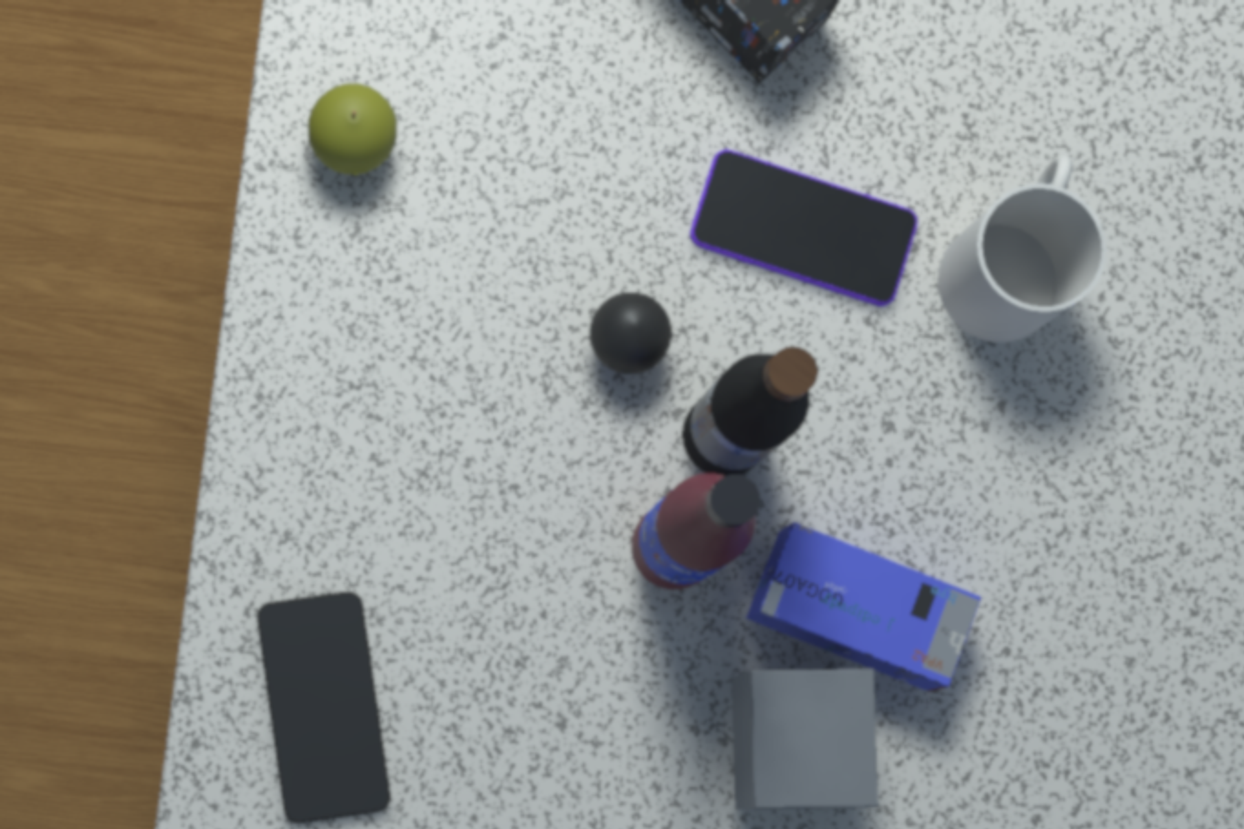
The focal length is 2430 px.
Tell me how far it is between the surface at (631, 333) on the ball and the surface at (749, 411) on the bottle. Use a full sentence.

The direct distance between the surface at (631, 333) on the ball and the surface at (749, 411) on the bottle works out to 0.5 feet.

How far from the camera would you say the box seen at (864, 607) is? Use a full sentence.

Relative to the camera, the box seen at (864, 607) sits at a depth of 5.3 feet.

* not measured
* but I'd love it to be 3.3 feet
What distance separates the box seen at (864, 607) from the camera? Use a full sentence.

In camera coordinates, the box seen at (864, 607) has a depth of 5.3 feet.

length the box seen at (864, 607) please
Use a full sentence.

The true length of the box seen at (864, 607), not its pixel size, is 0.5 feet.

